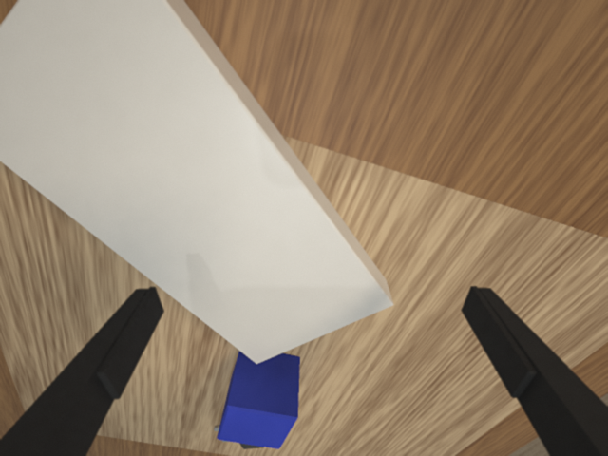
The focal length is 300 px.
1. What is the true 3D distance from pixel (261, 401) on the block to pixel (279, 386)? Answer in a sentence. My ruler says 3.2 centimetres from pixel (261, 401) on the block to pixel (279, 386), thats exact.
Taking depth into account, pixel (261, 401) on the block and pixel (279, 386) are 3.2 centimetres apart.
